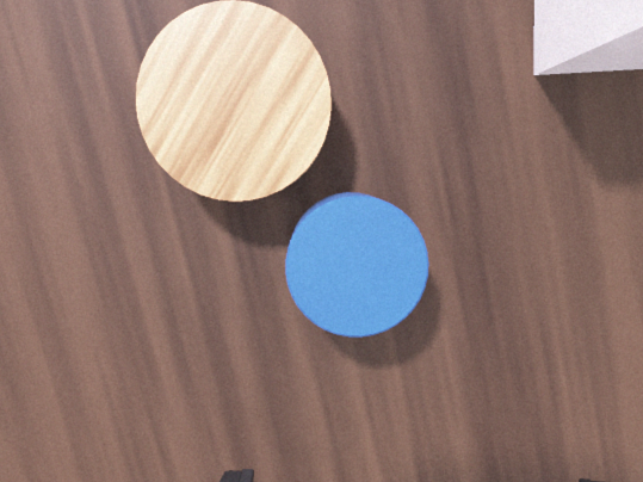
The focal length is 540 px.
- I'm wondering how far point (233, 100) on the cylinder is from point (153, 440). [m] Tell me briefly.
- 0.109 m or so.
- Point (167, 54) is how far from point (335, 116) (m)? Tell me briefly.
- Just about 0.05 m.
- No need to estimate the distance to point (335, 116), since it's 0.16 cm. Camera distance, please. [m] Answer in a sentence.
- Roughly 0.157 m. The 0.16 cm figure must have the wrong number or unit.
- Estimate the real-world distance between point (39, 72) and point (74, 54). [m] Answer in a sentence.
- My estimate is 0.011 m.
